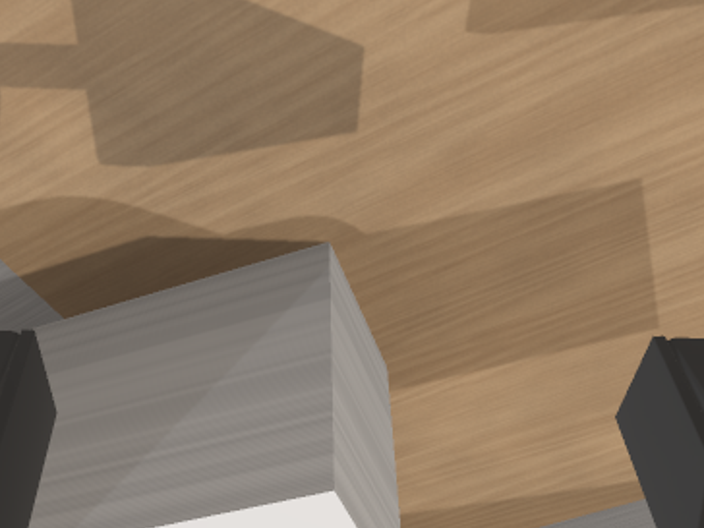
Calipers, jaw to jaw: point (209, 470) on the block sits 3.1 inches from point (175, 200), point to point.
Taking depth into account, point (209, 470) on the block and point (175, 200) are 3.1 inches apart.
